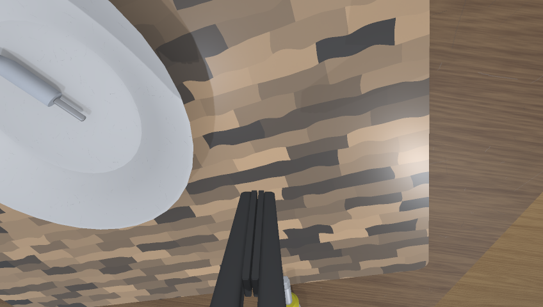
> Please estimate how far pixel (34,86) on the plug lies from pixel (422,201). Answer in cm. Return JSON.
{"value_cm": 26}
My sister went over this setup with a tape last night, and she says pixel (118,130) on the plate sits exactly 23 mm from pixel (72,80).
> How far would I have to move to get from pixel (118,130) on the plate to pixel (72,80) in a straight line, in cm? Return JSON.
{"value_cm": 2.3}
